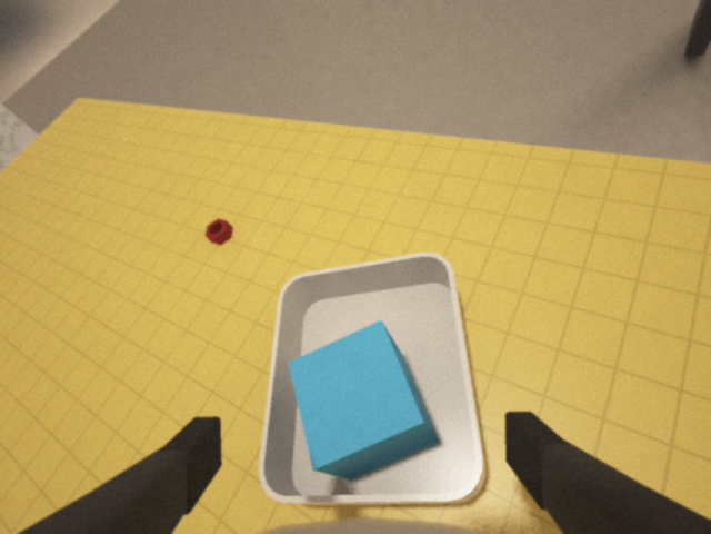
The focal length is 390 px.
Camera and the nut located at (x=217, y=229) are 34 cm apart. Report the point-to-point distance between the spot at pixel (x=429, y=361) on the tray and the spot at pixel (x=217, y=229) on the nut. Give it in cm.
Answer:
21.6 cm
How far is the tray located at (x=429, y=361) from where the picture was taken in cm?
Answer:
22.5 cm
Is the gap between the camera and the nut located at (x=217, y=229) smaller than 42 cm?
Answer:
yes
